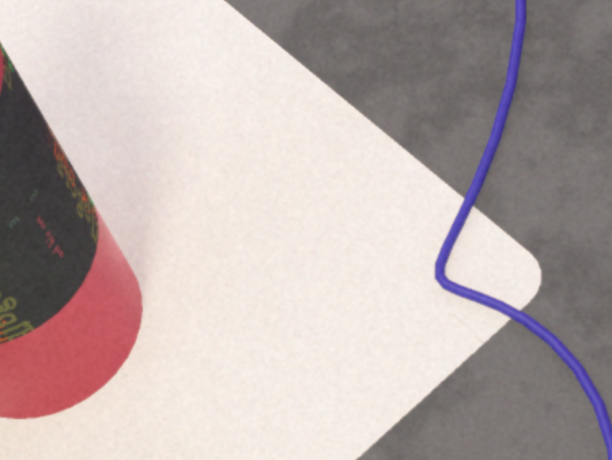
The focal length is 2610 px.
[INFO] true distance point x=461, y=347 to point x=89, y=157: 5.3 in
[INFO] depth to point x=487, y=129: 28.9 in
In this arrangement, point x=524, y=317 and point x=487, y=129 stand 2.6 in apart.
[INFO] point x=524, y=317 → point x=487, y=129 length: 2.6 in
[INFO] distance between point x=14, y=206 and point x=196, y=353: 3.5 in
